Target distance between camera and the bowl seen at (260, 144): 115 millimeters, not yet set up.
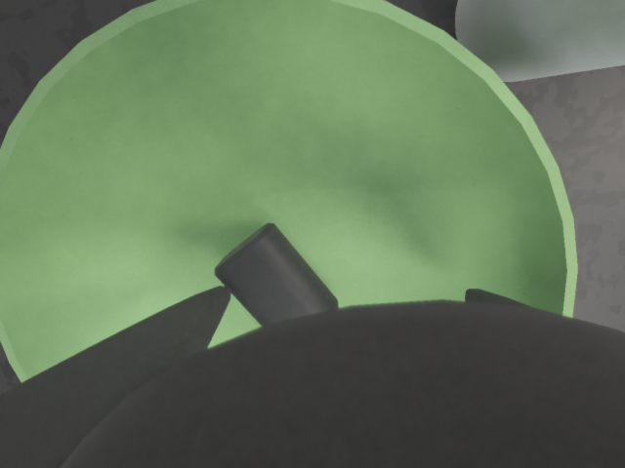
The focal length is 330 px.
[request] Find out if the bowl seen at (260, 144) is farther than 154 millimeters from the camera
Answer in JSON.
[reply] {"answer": false}
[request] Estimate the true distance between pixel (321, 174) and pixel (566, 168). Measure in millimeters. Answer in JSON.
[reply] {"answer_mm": 101}
